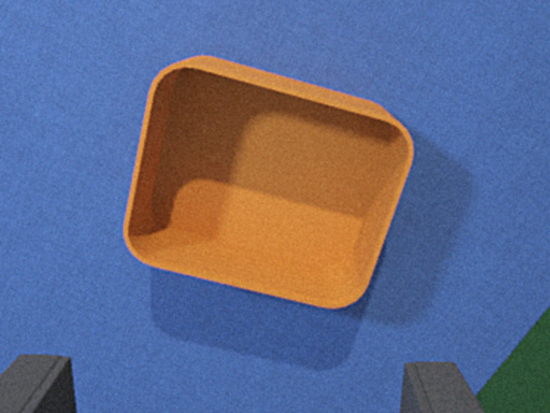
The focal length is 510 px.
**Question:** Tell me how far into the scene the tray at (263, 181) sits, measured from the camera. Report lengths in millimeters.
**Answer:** 268

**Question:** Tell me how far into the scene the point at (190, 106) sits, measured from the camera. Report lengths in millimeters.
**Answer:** 256

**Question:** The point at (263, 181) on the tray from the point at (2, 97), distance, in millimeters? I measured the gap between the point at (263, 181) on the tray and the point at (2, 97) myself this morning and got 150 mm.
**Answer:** 150

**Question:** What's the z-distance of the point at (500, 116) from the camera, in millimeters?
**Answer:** 280

